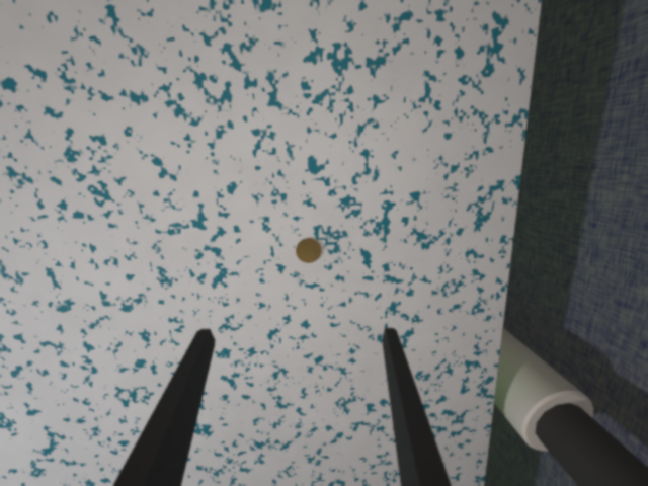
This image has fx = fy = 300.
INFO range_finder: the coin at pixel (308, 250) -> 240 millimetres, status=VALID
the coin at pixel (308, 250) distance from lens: 240 millimetres
